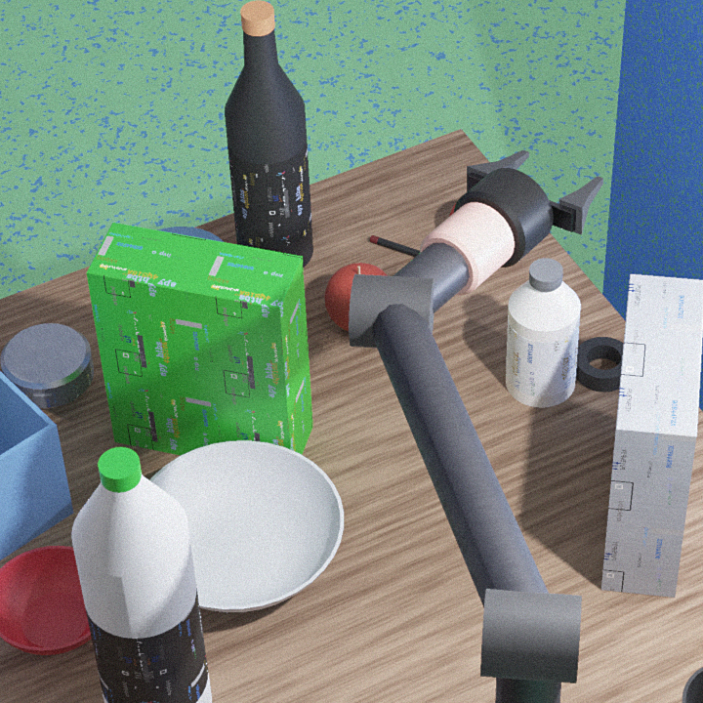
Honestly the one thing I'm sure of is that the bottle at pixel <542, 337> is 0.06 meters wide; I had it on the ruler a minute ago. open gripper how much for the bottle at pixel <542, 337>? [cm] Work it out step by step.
Real size ≈ 6.0 cm (given)
Answer: 6.0 cm
